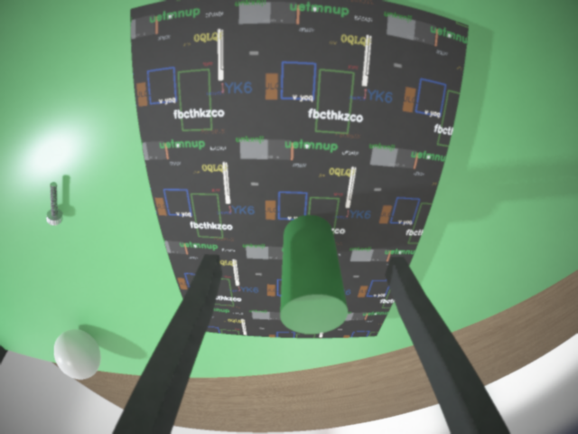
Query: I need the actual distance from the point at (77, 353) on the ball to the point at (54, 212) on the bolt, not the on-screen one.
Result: 0.191 meters
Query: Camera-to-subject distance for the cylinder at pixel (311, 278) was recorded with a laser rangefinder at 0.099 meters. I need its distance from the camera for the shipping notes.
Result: 0.099 meters
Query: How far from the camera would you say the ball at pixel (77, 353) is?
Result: 0.215 meters
